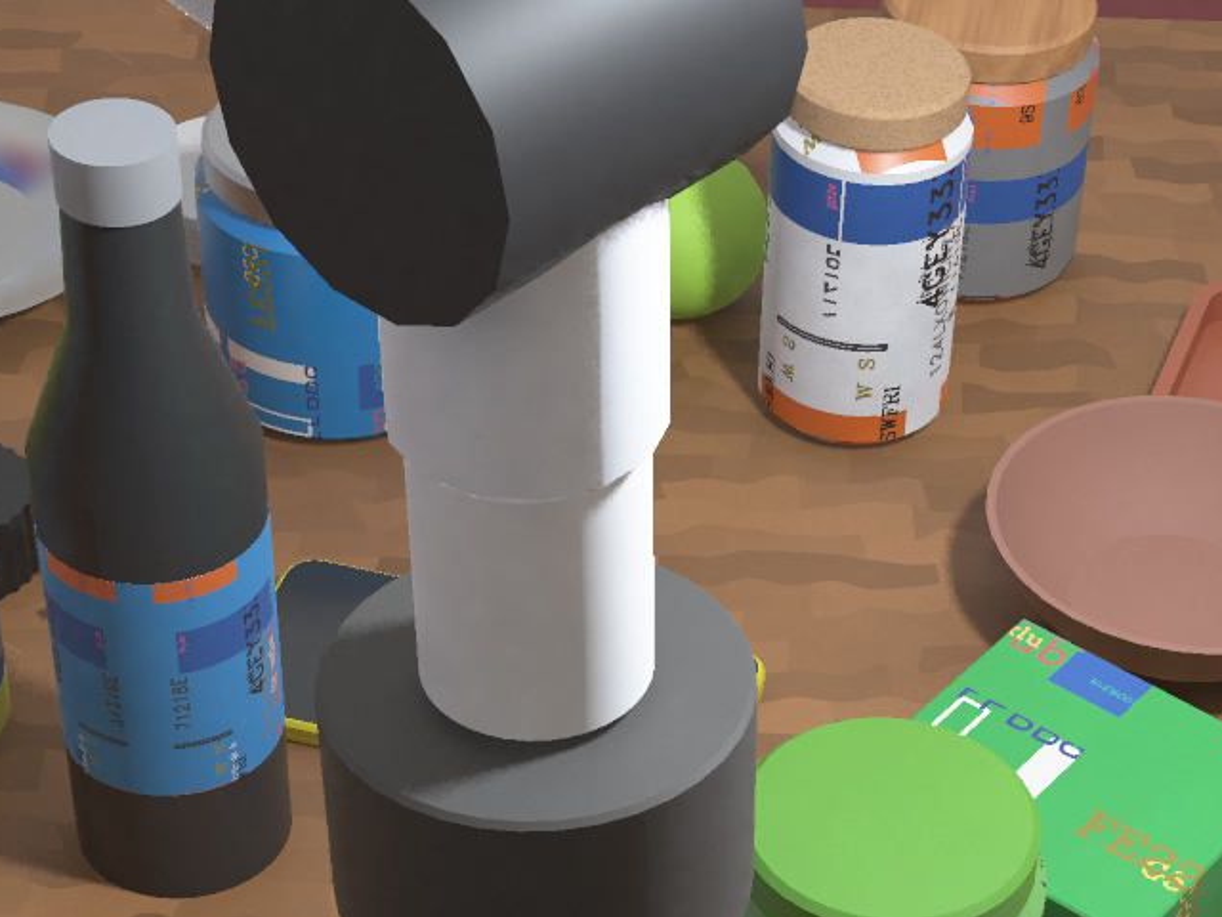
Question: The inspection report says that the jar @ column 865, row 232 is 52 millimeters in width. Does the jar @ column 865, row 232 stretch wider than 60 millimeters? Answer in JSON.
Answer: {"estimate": false}

